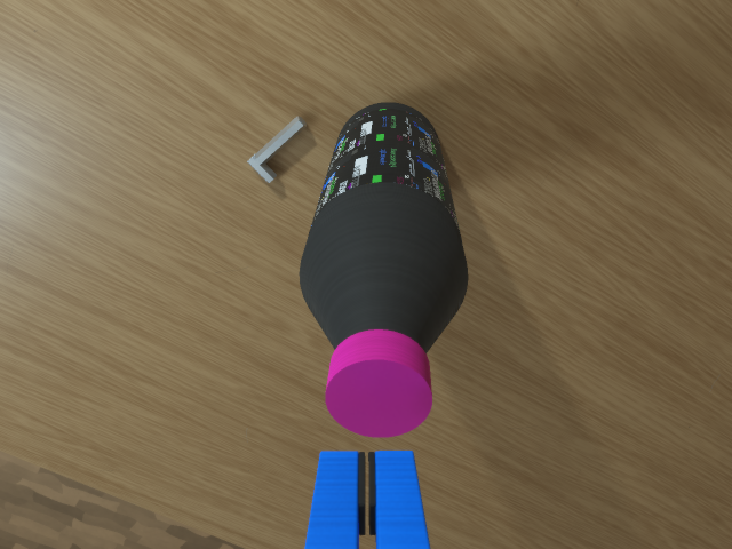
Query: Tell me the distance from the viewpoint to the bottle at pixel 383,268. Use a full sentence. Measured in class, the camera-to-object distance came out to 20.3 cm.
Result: The camera sees the bottle at pixel 383,268 at a depth of 20.3 cm.
